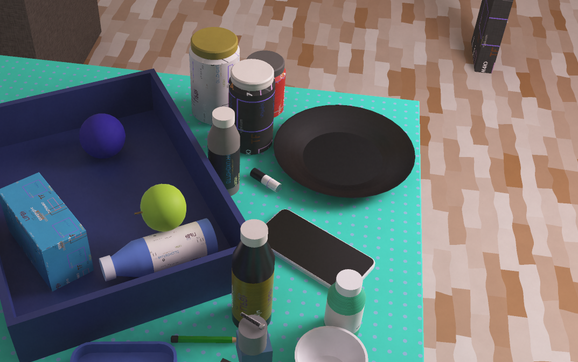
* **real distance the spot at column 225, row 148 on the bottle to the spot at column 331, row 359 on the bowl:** 31 centimeters
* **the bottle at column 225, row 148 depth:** 99 centimeters
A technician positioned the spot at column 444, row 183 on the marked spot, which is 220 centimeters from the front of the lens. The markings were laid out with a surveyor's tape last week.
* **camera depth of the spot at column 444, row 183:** 220 centimeters
